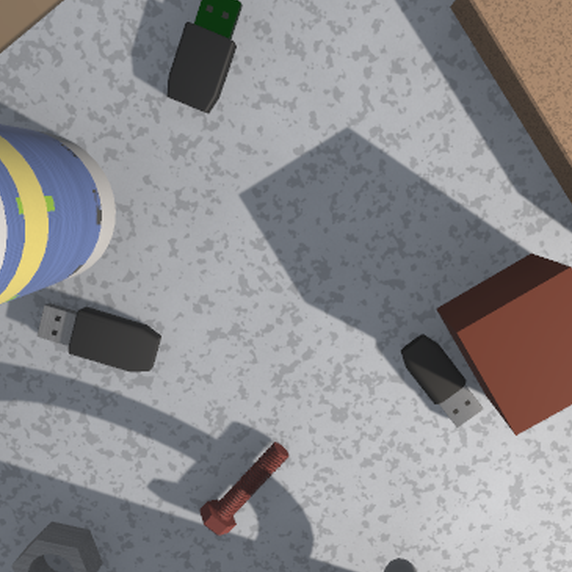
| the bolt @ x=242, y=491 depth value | 0.241 m |
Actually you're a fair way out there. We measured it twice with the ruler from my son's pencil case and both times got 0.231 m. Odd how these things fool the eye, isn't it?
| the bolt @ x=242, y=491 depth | 0.231 m |
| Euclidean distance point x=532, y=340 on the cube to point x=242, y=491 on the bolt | 0.112 m |
